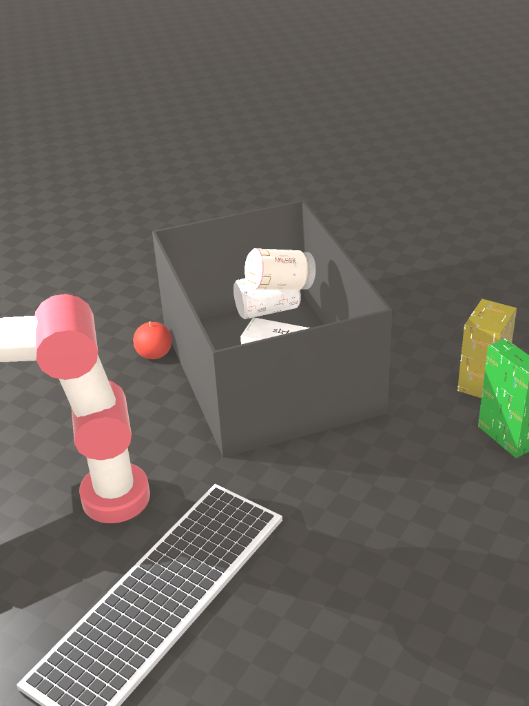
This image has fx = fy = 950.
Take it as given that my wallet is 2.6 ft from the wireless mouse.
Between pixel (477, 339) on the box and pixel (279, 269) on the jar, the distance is 1.2 ft.
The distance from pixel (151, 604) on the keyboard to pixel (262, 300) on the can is 2 ft.
